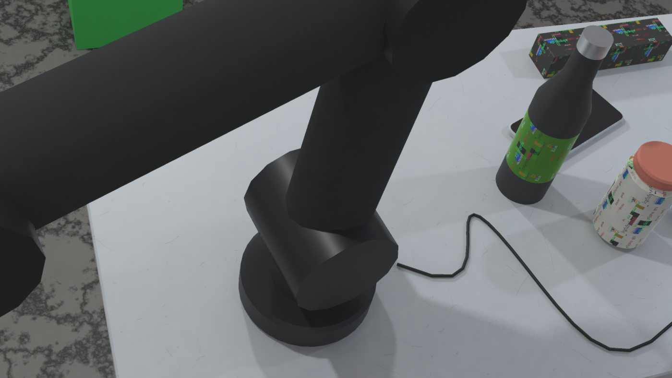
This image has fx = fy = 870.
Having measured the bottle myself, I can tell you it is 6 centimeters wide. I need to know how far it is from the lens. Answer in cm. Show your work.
Physical size = 6.0 cm (from the question)
Opposite edges: (531, 101), (582, 127)
Size in the image = √((582 − 531)² + (127 − 101)²) = 57 px
Distance = focal length × physical size ÷ size in the image = 870 × 6.0 ÷ 57 = 91.6 cm
